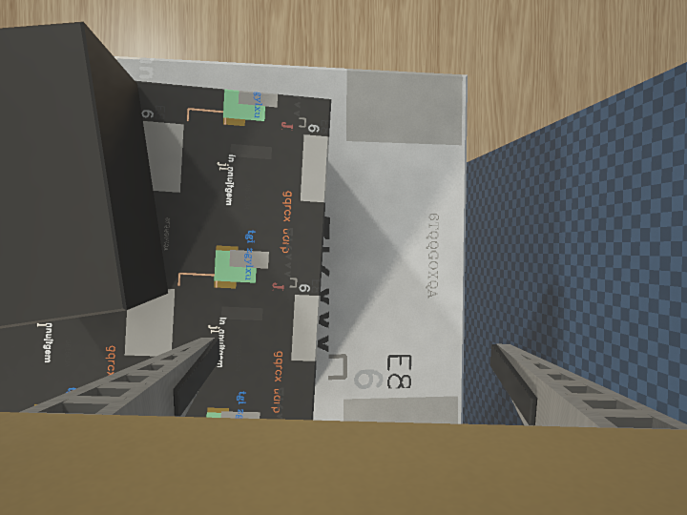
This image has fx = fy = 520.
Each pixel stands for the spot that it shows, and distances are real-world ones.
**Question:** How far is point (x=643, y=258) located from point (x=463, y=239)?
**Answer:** approx. 14.5 centimeters

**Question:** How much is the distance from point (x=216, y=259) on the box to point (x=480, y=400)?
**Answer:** approx. 54.4 centimeters

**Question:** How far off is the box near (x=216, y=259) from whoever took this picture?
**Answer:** approx. 21.9 centimeters

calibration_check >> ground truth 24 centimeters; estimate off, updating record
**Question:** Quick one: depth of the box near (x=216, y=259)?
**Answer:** 24 centimeters

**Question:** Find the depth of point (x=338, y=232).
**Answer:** approx. 35.6 centimeters

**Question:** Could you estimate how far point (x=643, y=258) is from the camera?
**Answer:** approx. 41 centimeters

